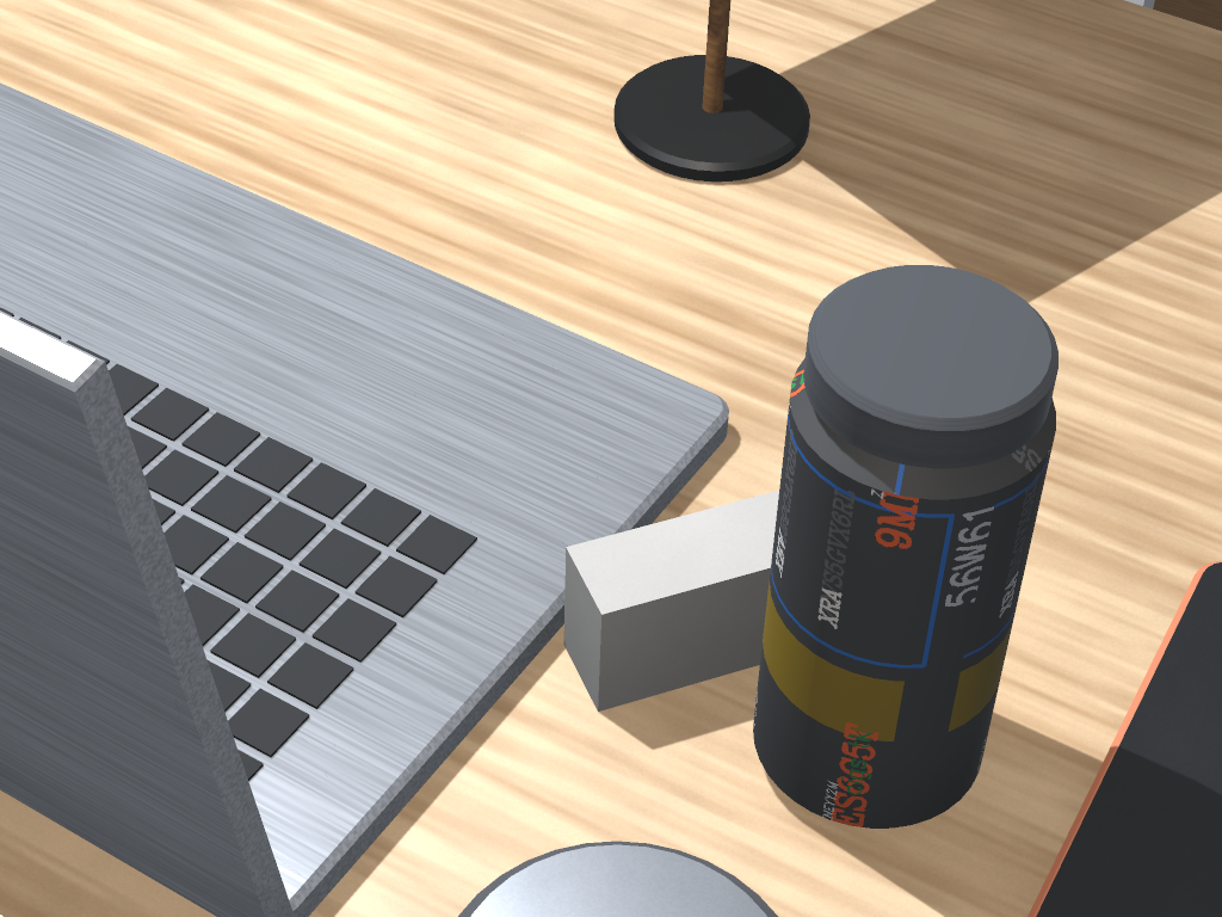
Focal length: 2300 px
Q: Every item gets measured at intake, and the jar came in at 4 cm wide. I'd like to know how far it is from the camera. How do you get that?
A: Real size = 4.0 cm (from the question)
Endpoints: (774, 532), (1026, 560)
Apparent size = sqrt((1026 - 774)**2 + (560 - 532)**2) = 254 px
Distance = focal length * real size / apparent size = 2300 * 4.0 / 254 = 36.2 cm
